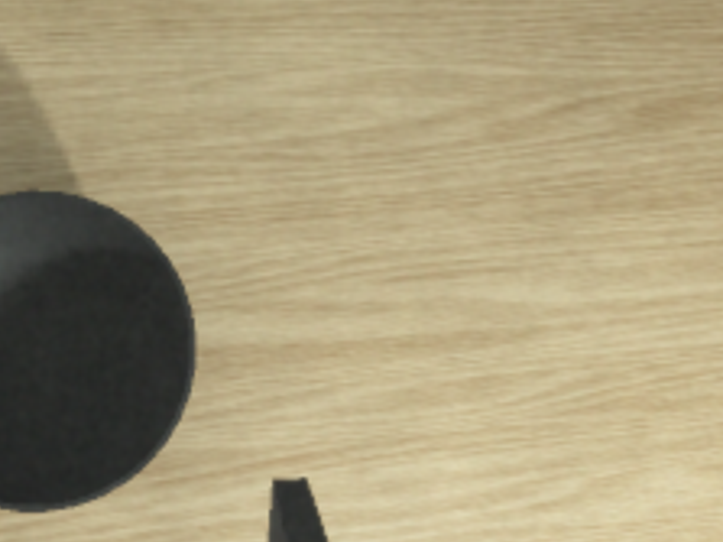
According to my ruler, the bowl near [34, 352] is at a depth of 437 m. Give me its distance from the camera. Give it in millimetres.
Roughly 437 mm. The 437 m figure must have the wrong number or unit.
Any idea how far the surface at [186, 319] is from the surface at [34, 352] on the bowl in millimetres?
Somewhere around 83 mm.
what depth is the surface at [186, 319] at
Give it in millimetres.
I'd estimate 422 mm.
